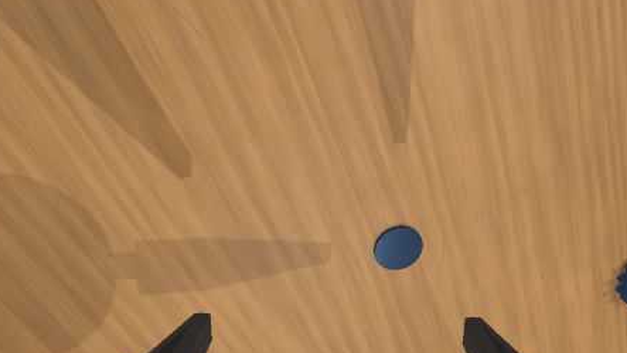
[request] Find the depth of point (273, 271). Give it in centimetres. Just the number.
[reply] 20
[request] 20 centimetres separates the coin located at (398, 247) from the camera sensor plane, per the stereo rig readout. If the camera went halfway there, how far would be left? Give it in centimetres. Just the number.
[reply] 10
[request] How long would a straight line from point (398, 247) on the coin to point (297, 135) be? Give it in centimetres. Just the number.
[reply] 7
